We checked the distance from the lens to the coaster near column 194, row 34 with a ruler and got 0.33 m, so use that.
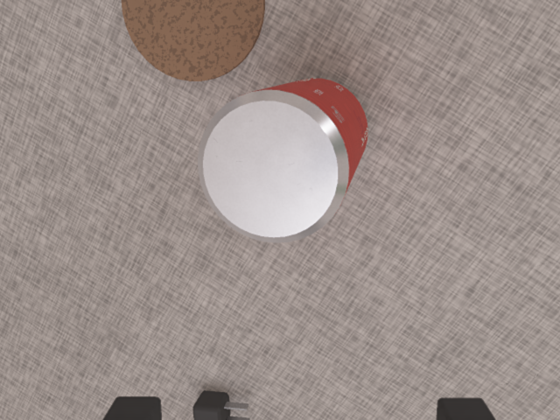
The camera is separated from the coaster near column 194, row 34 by 0.33 m.
